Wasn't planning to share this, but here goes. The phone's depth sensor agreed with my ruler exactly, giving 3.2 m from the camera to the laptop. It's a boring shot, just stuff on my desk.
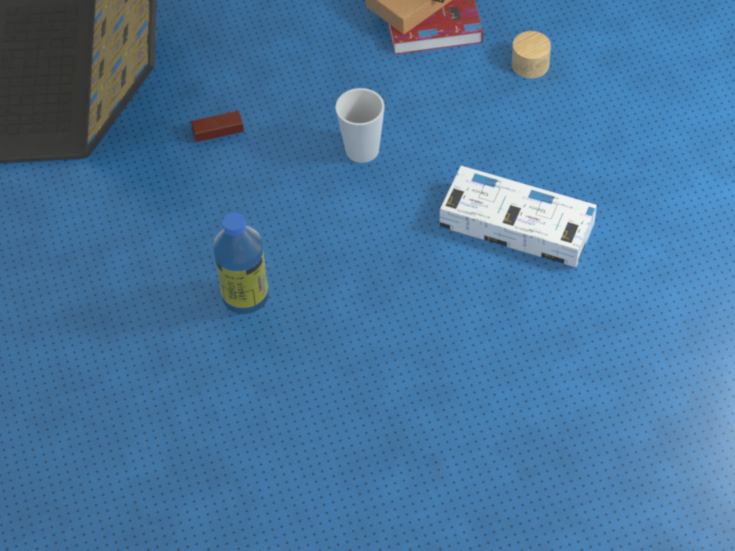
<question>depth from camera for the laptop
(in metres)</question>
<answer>3.2</answer>
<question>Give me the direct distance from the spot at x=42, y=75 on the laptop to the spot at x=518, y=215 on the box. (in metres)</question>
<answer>0.93</answer>
